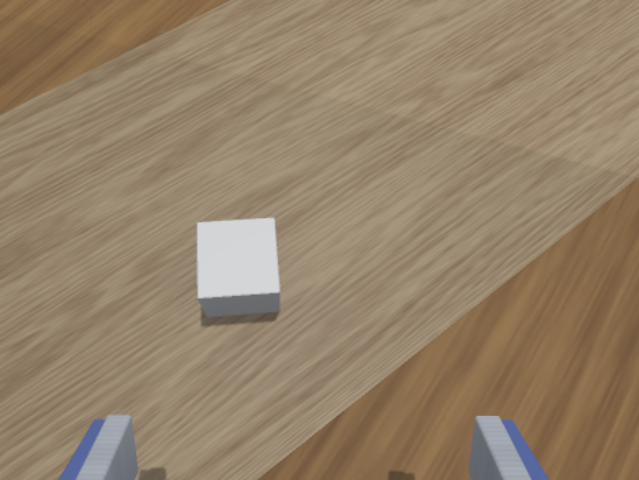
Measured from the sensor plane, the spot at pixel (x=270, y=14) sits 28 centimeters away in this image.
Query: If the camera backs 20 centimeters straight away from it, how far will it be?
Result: 48 centimeters
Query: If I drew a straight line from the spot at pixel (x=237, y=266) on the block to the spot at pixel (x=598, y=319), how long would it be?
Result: 15.4 centimeters
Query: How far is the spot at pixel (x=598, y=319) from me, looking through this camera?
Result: 23.4 centimeters
